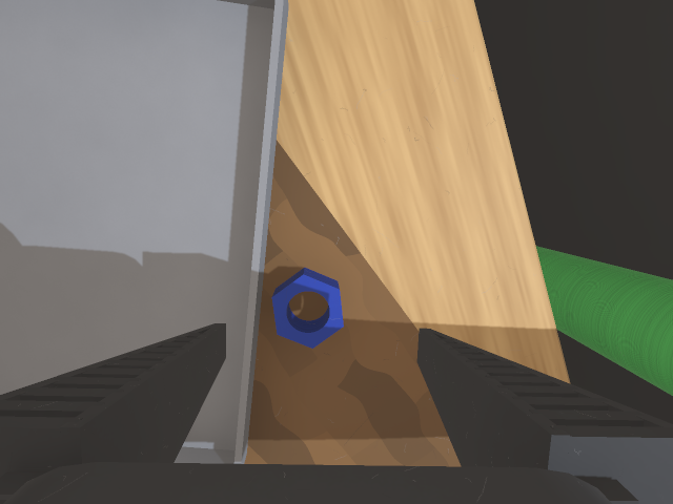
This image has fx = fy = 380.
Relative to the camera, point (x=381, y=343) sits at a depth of 9.5 inches.
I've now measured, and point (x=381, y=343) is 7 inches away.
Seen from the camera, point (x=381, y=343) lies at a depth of 7 inches.
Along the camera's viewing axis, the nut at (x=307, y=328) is 6.5 inches out.
